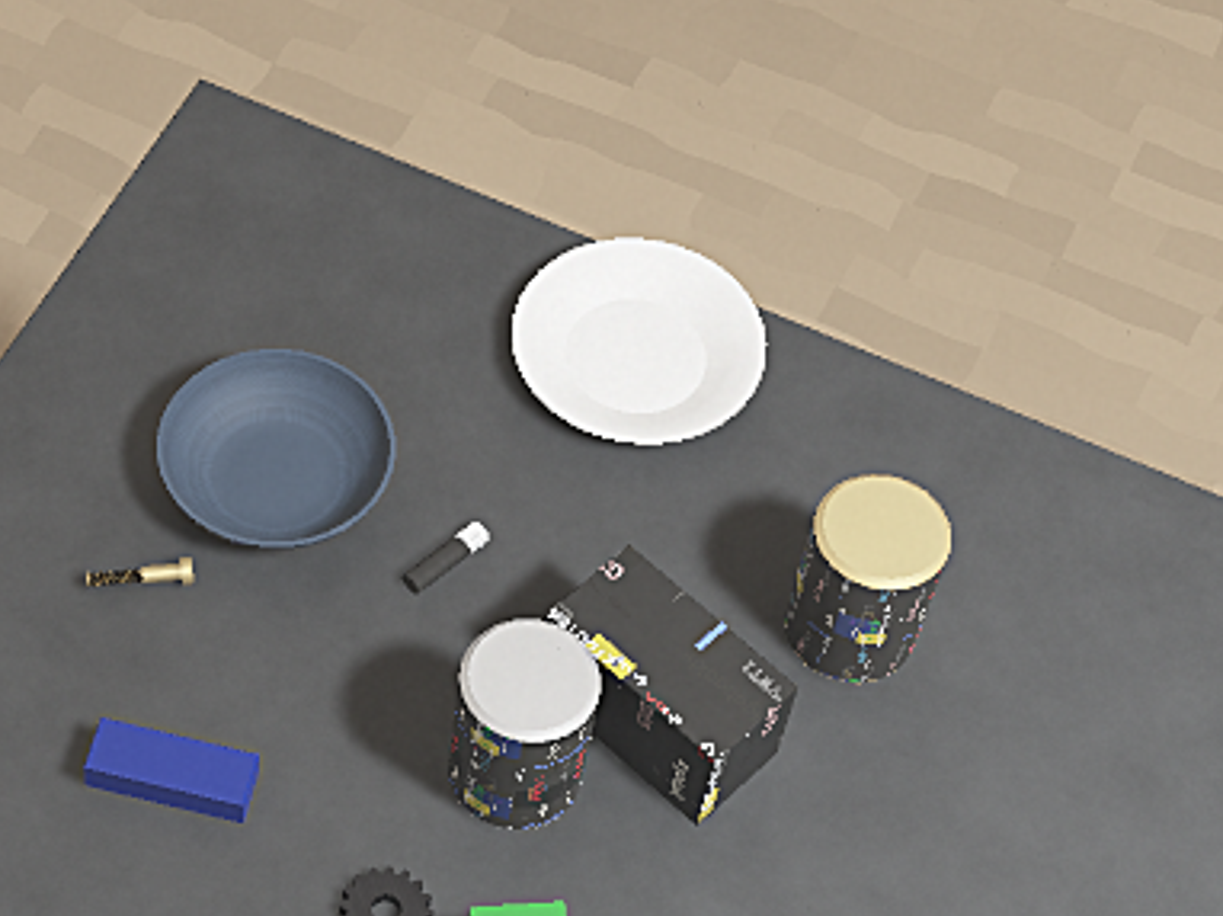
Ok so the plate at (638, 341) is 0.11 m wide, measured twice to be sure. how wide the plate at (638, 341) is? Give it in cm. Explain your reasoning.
Real span = 11.0 cm, as given
Answer: 11.0 cm
